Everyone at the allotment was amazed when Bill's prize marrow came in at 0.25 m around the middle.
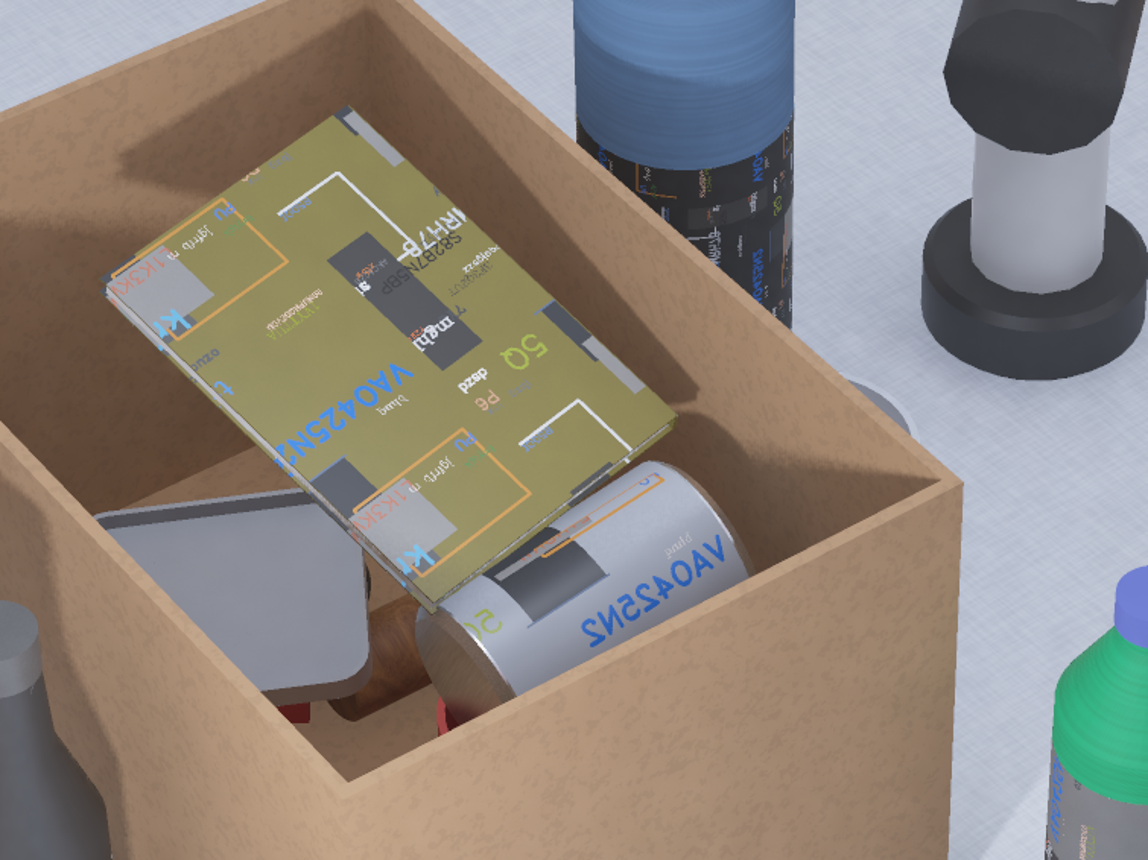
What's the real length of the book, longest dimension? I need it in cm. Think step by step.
Depth: about 188.1 cm
Endpoints: (222, 192), (557, 518)
Apparent span = sqrt((557 - 222)^2 + (518 - 192)^2) = 467 px
Focal length: about 5080 px
Physical span = depth * apparent span / focal length = 188.1 * 467 / 5080 = 17.3 cm
